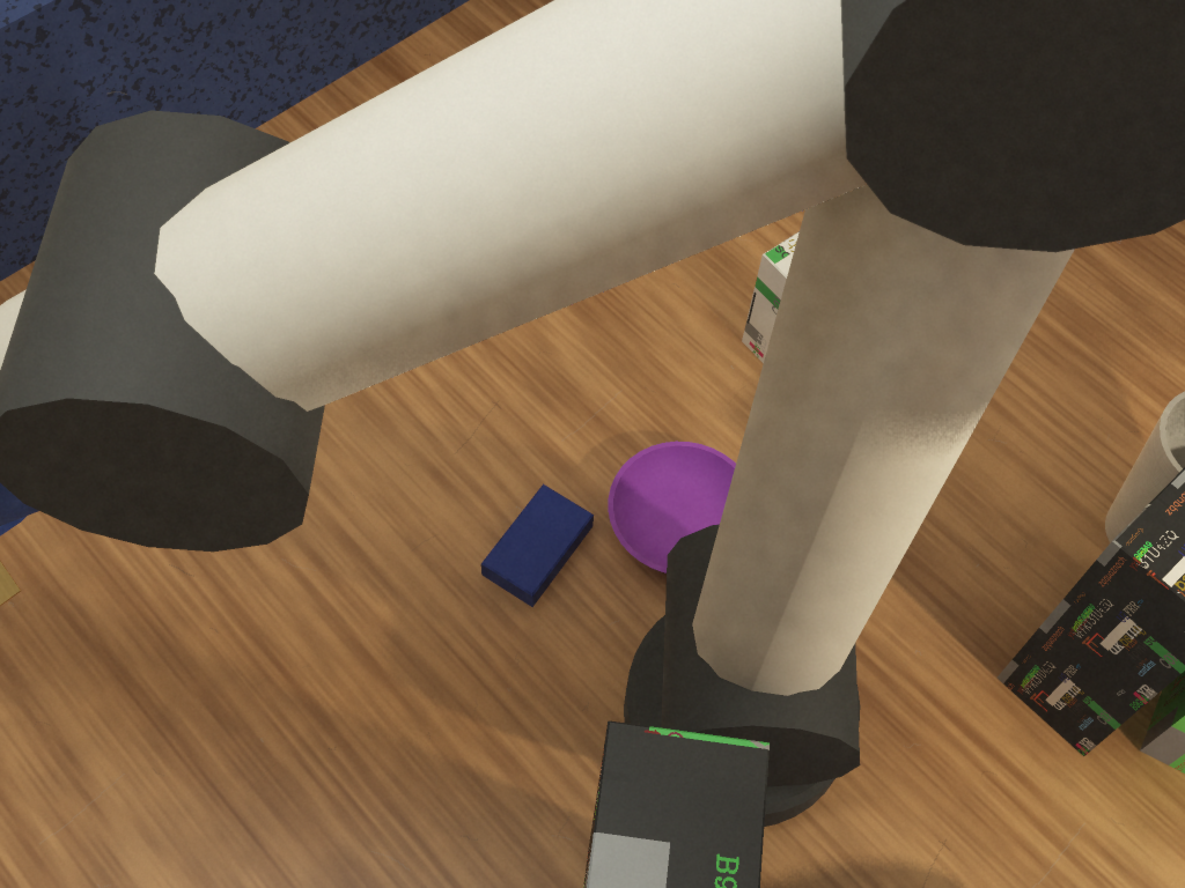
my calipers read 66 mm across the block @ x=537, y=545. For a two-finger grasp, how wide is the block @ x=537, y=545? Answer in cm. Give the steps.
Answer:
Real size = 6.6 cm (from the question)
Answer: 6.6 cm
